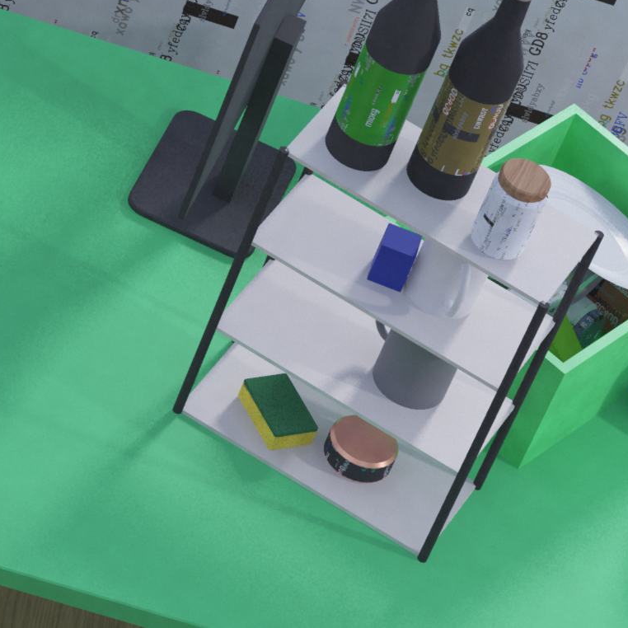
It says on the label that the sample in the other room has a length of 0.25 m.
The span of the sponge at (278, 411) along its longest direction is 0.1 m.
